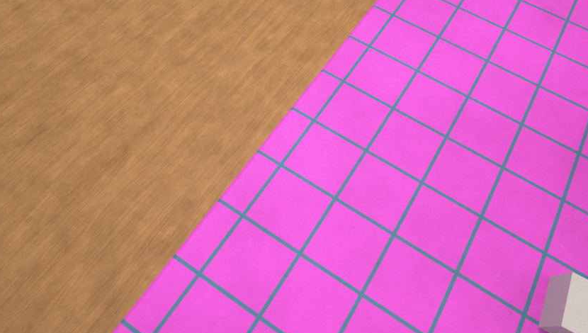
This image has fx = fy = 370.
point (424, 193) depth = 218 mm.
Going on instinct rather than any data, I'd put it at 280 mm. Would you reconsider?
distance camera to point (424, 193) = 218 mm.
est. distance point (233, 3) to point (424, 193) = 1304 mm.
